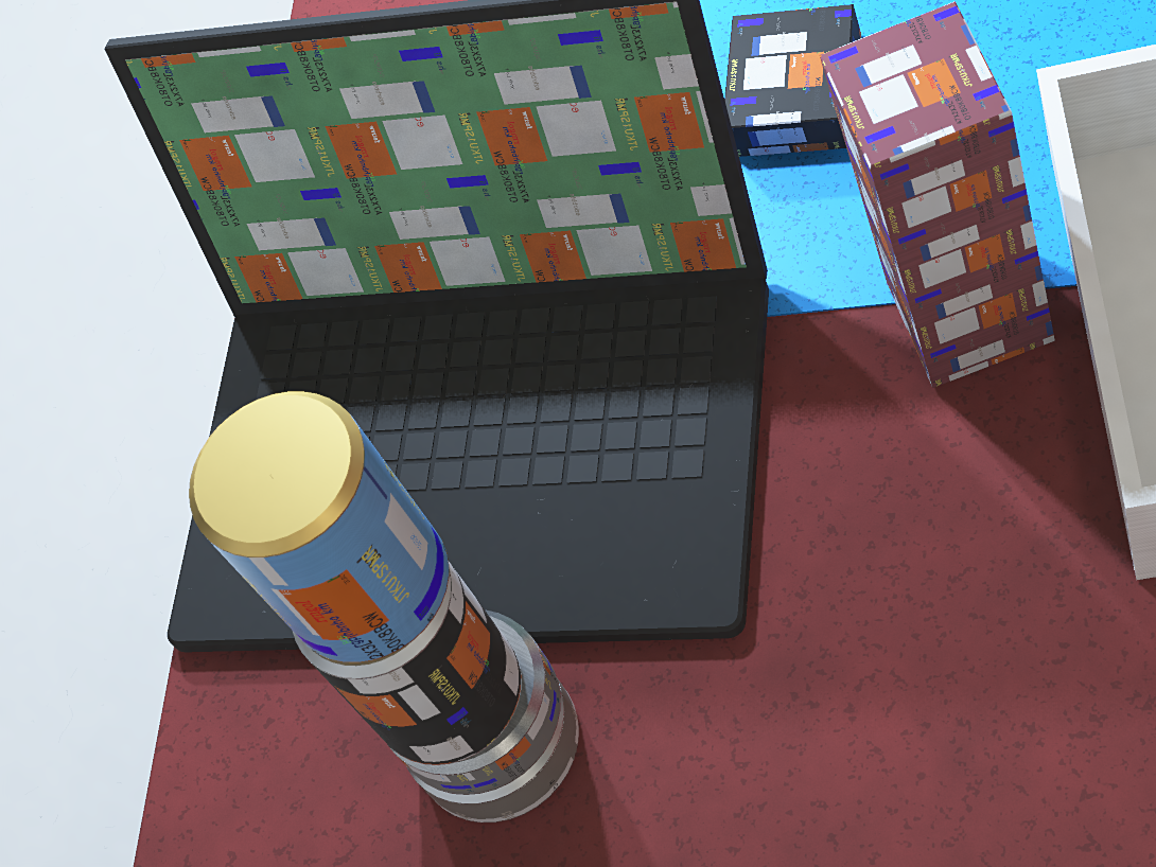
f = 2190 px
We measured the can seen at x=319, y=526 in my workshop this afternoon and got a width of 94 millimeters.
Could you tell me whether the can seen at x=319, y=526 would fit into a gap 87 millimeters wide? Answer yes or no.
no

